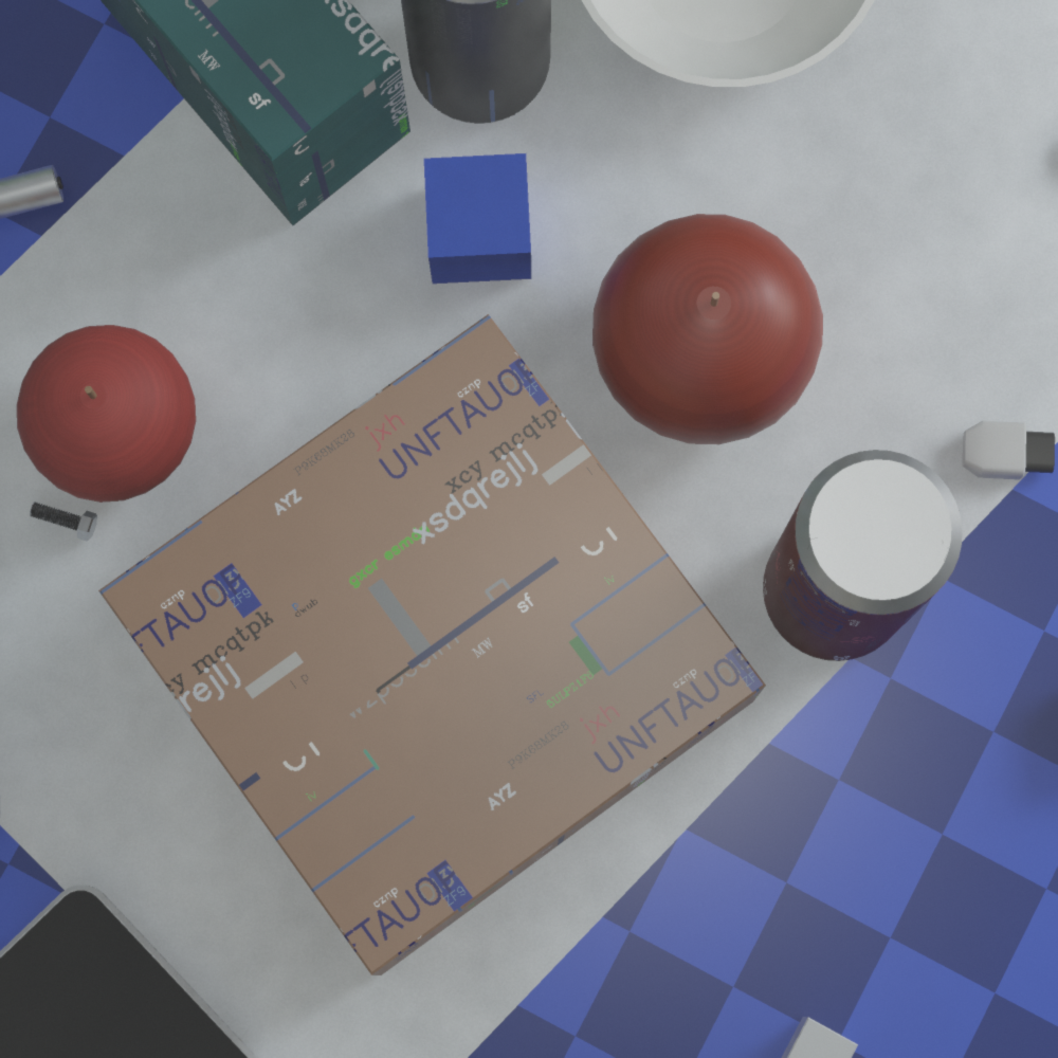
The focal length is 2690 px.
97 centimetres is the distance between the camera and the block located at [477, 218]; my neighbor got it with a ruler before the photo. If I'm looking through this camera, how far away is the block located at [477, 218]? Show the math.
Depth ~ 97.0 cm (given)
No estimate is needed, so the answer is 97.0 cm.
